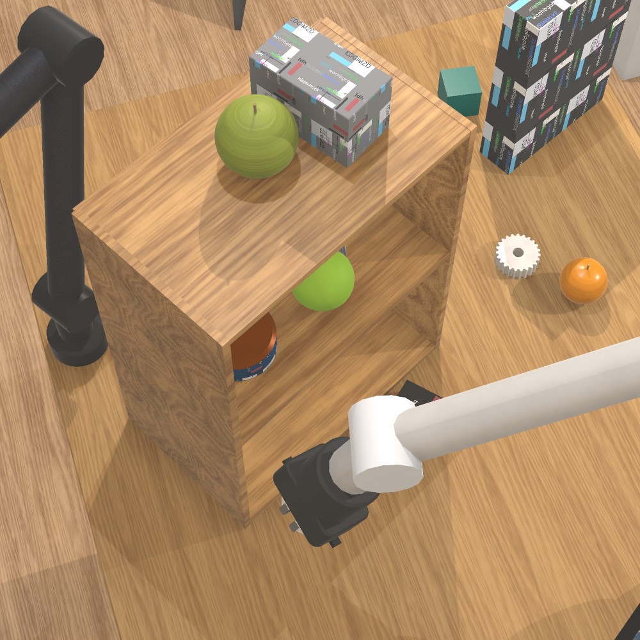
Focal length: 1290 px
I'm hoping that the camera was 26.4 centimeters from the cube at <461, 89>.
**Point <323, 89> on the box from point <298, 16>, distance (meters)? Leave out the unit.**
1.822

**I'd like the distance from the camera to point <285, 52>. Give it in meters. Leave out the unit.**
1.2

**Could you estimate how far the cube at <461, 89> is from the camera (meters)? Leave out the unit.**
1.771

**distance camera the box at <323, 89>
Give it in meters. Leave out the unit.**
1.178

